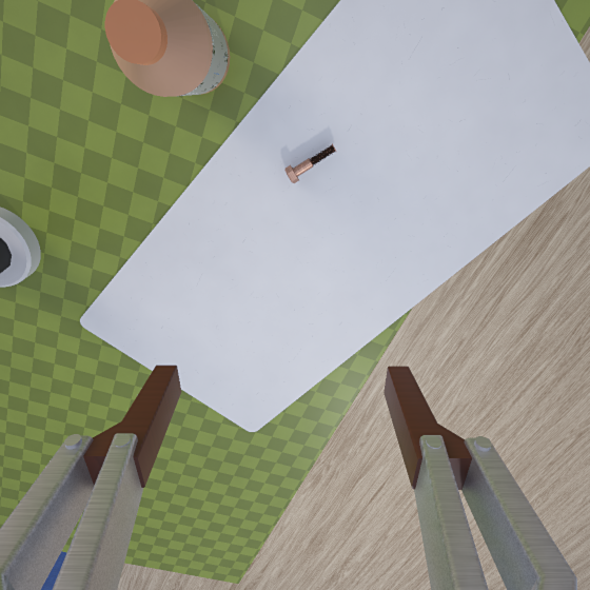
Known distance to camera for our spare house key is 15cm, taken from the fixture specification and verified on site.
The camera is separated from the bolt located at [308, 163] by 38cm.
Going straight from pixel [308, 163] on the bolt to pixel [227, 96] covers 10cm.
